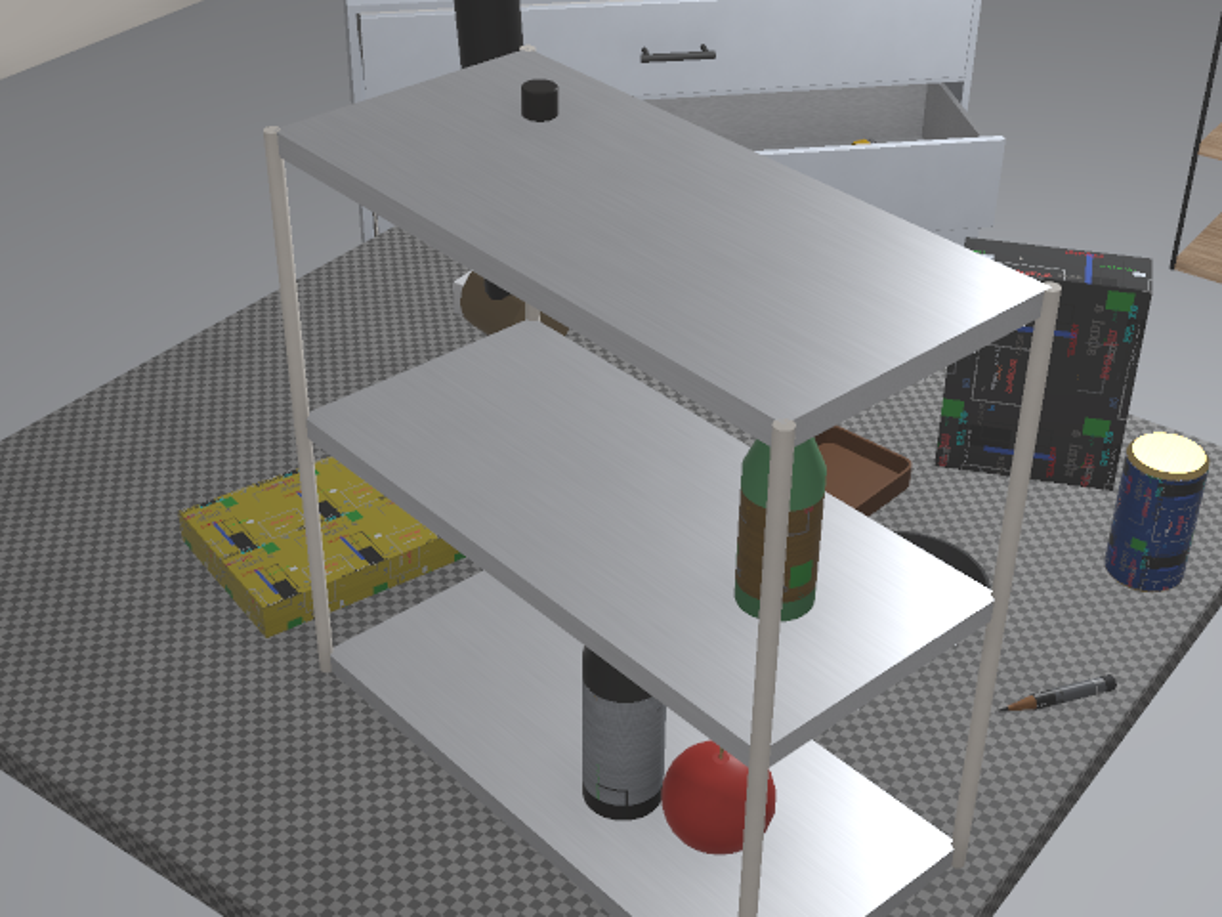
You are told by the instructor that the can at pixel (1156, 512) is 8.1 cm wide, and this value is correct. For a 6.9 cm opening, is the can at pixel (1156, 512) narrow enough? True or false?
false
